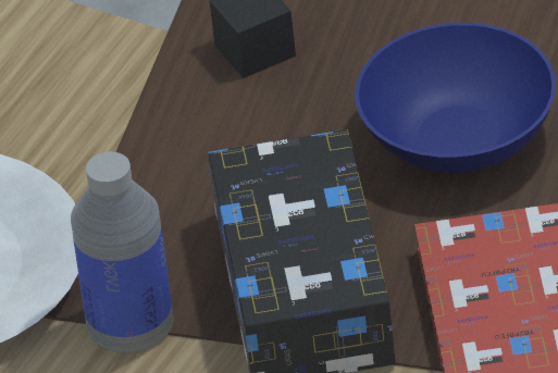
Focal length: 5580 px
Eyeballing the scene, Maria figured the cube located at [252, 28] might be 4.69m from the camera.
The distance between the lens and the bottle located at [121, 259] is 3.8m.
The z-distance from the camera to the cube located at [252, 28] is 4.03m.
